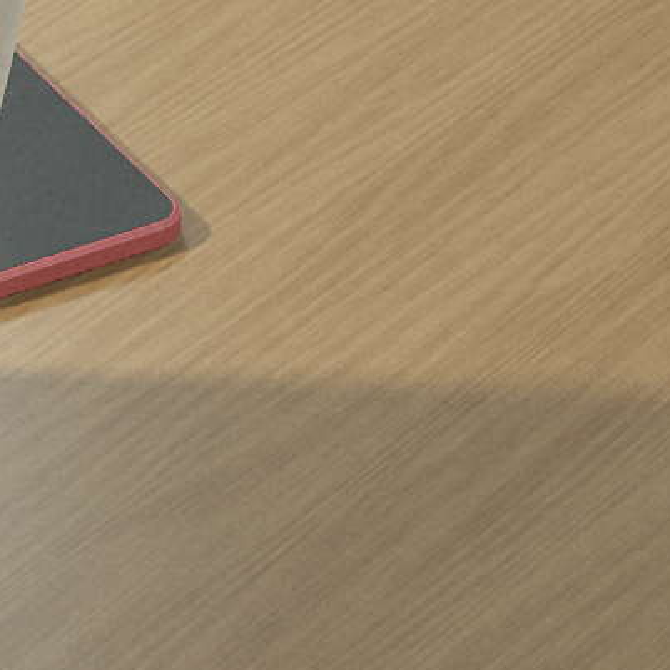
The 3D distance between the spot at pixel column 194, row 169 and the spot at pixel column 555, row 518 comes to 183 mm.
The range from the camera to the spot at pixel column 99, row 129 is 1150 mm.
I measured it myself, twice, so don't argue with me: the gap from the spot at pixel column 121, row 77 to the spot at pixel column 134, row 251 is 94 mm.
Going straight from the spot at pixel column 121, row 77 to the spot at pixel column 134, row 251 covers 94 mm.
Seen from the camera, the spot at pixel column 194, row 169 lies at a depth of 1145 mm.
